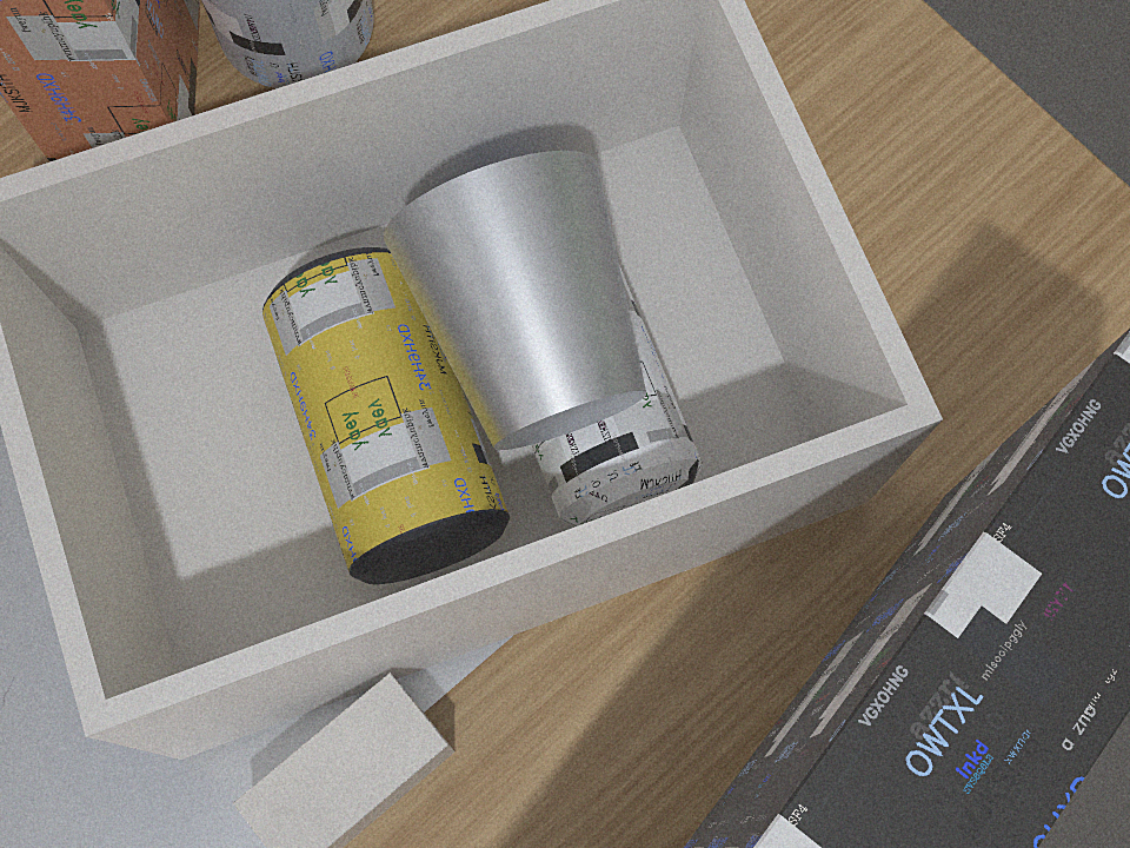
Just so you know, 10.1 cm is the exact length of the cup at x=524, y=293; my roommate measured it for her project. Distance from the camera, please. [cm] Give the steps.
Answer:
True size: about 10.1 cm (from the question)
Opposite edges: (480, 169), (567, 432)
Size in pixels = sqrt((567 - 480)^2 + (432 - 169)^2) = 277 px
Focal length: about 1410 px
Distance = focal length * true size / size in pixels = 1410 * 10.1 / 277 = 51.4 cm
